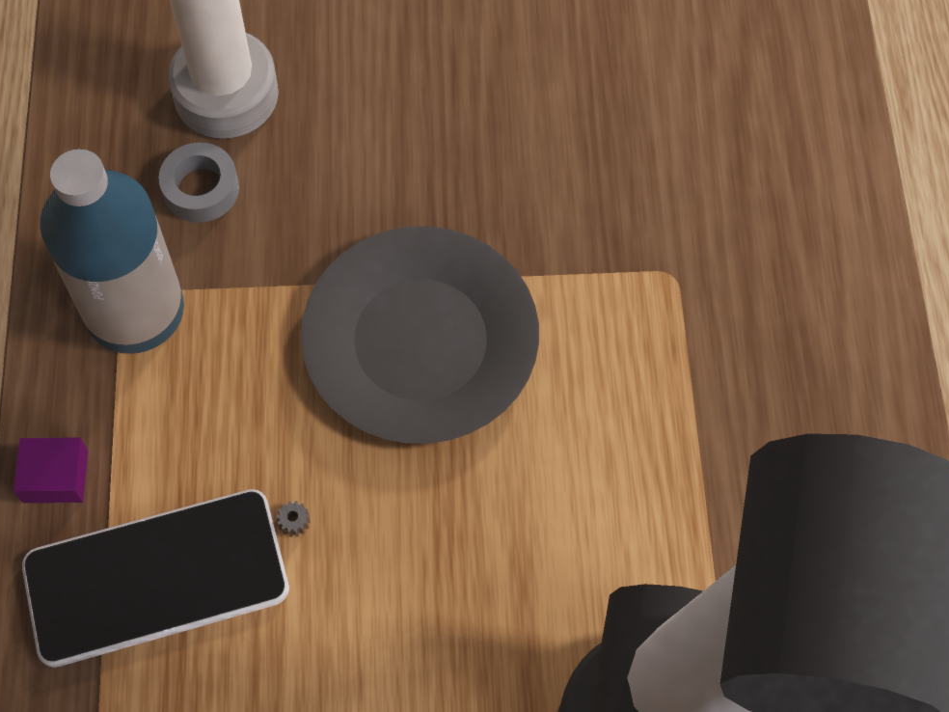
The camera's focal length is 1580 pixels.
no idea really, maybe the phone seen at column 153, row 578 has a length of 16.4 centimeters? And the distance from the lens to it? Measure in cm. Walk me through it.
True span ≈ 15.5 cm
Edge pixels: (29, 612), (278, 543)
Span in pixels = √((278 − 29)² + (612 − 543)²) = 258 px
Distance = focal length × true span ÷ span in pixels = 1580 × 15.5 ÷ 258 = 94.9 cm
